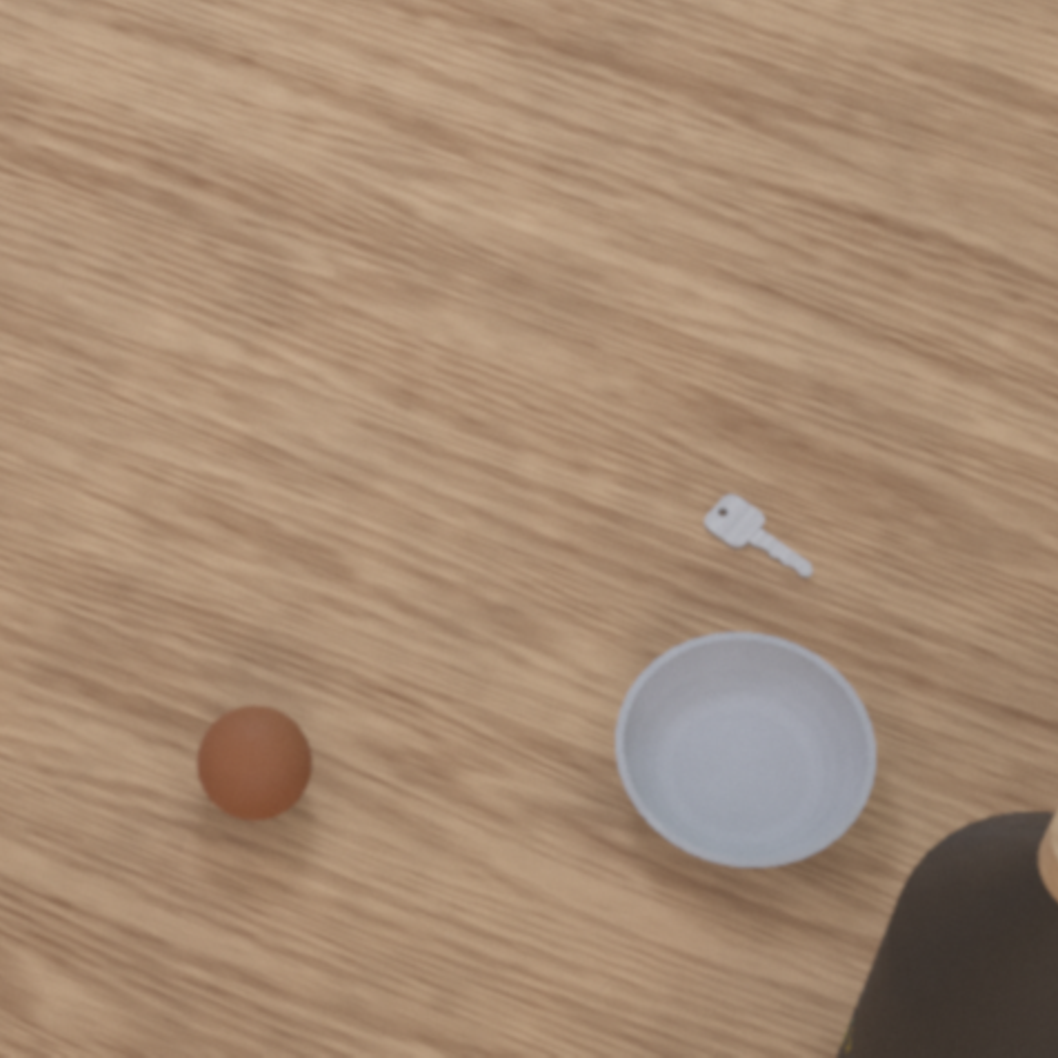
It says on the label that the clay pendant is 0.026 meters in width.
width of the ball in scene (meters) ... 0.041
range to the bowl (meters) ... 1.074
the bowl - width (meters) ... 0.095
